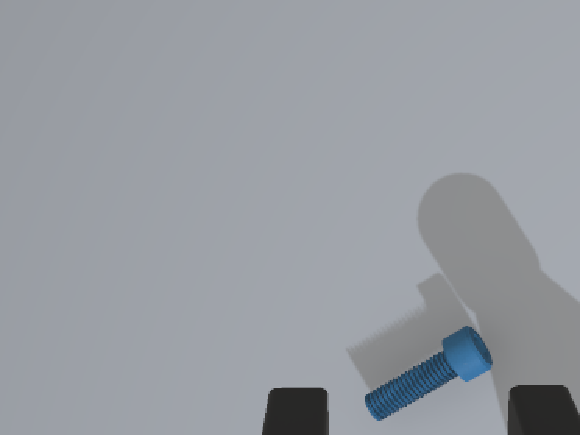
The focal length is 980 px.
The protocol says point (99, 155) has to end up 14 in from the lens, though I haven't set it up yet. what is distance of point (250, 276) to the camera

Roughly 16.6 in.

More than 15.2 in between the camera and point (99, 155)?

yes

